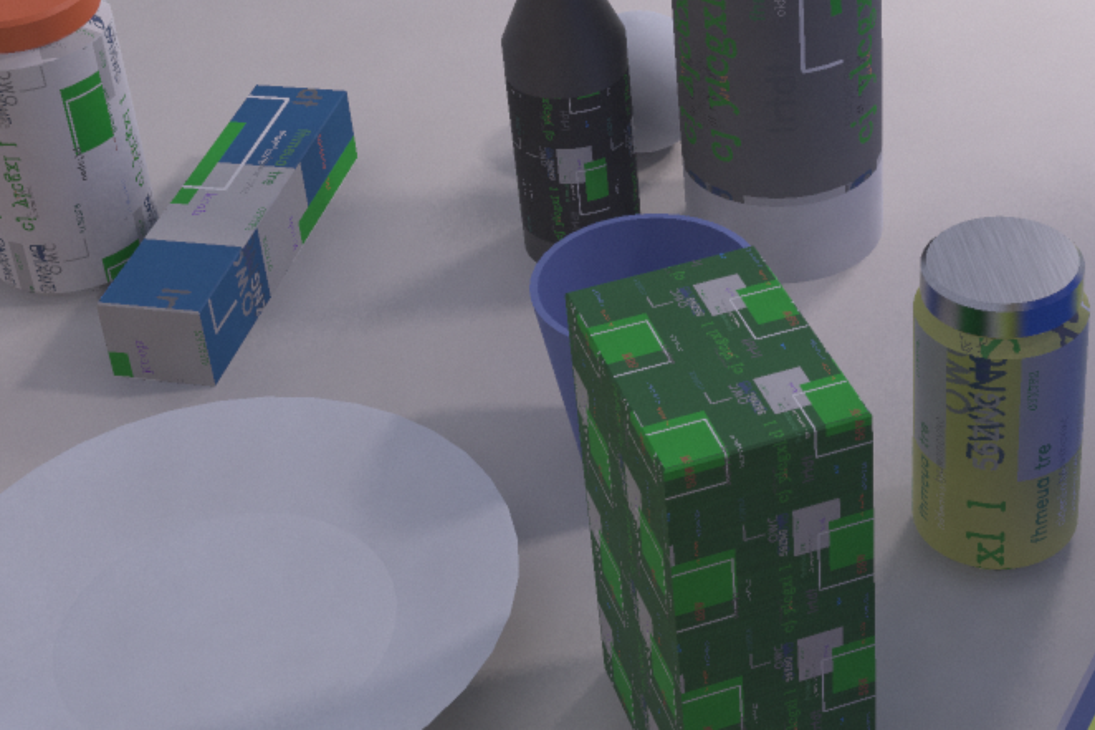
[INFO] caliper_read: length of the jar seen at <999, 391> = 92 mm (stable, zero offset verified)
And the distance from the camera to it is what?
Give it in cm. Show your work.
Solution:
Real size ≈ 9.2 cm (your figure)
Opposite edges: (1001, 217), (1001, 568)
Size in the image = 568 - 217 = 351 px
Focal length ≈ 2220 px
Depth = focal length · real size / size in the image = 2220 · 9.2 / 351 = 58.2 cm
